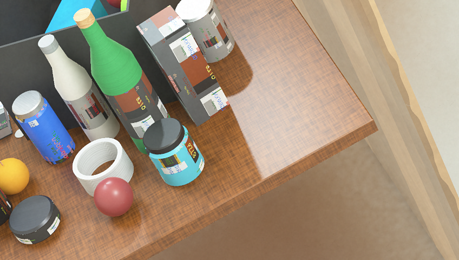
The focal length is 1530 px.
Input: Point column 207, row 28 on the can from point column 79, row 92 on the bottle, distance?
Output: about 25 centimeters
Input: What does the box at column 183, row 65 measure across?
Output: about 7 centimeters
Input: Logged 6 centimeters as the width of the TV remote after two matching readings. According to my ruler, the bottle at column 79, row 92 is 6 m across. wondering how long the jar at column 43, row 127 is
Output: about 14 centimeters
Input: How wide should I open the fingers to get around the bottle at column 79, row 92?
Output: Roughly 6 centimeters. The 6 m figure must have the wrong number or unit.
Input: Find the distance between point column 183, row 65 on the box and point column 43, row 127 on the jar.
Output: about 28 centimeters
